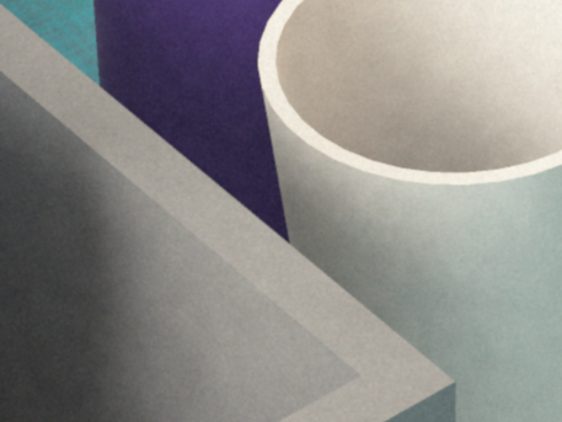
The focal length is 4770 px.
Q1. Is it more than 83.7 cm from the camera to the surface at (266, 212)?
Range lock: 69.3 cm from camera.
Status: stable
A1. No.

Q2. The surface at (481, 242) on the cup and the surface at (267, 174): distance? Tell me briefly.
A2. Straight line: 6.6 cm.

